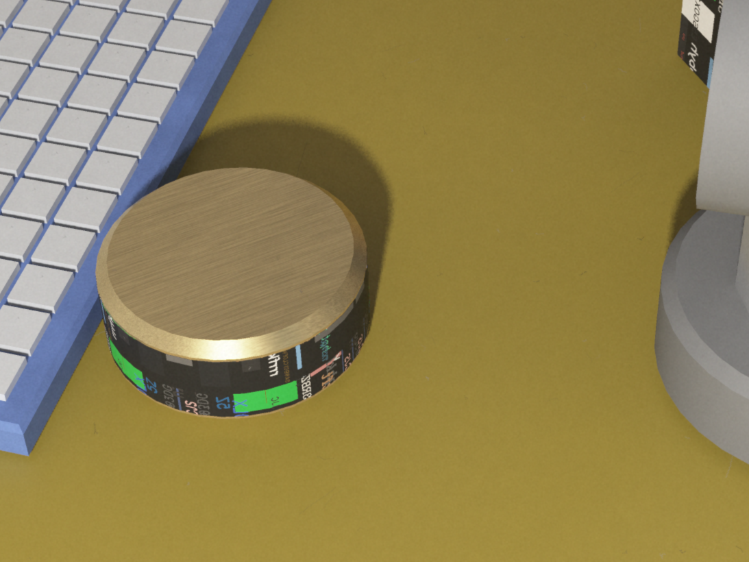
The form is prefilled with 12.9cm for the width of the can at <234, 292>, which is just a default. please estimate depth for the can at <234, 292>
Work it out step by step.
Physical size ≈ 8.3 cm
Edge pixels: (99, 300), (368, 286)
Apparent size = √((368 - 99)² + (300 - 286)²) = 269 px
Focal length ≈ 1860 px
Depth = focal length × physical size / apparent size = 1860 × 8.3 / 269 = 57.4 cm
